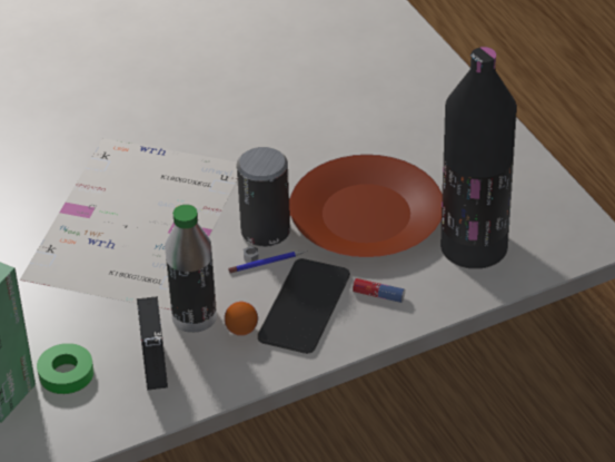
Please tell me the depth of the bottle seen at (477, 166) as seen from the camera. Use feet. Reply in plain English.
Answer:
Close to 7.6 feet.
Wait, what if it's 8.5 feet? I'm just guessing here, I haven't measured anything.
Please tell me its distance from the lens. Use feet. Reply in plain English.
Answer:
That's 7.6 feet.
